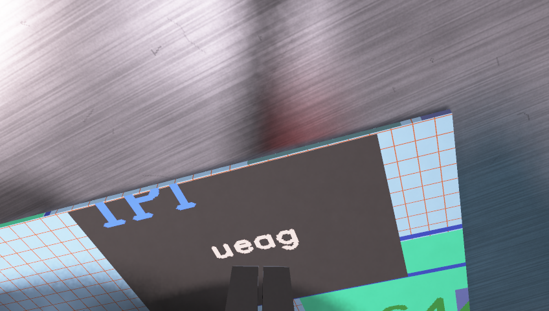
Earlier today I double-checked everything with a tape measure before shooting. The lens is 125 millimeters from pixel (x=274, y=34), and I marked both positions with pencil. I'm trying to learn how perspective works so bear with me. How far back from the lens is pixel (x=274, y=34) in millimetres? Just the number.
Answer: 125
